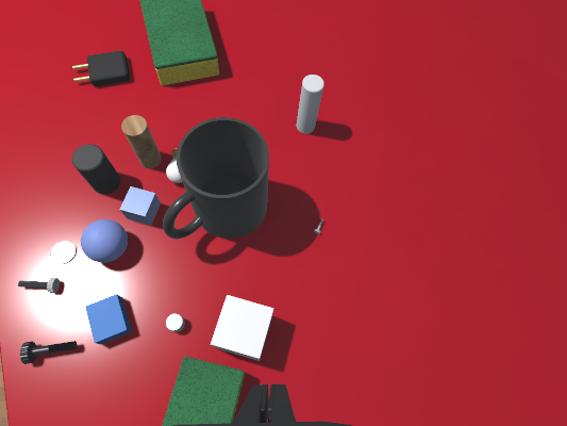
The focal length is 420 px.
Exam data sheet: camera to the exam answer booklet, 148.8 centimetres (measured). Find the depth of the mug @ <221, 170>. 47.3 centimetres.
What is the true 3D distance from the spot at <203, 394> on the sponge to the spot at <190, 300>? 9.3 centimetres.
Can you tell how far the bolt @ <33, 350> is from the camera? 39.4 centimetres.
